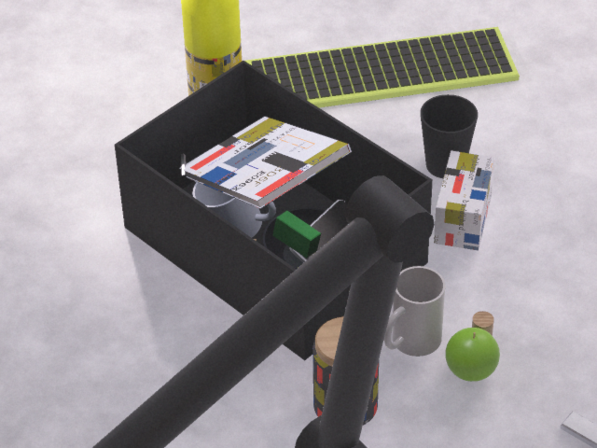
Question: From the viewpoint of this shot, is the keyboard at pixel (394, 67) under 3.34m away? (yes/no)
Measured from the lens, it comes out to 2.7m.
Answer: Yes

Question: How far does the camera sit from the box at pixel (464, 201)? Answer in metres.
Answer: Approximately 2.4m

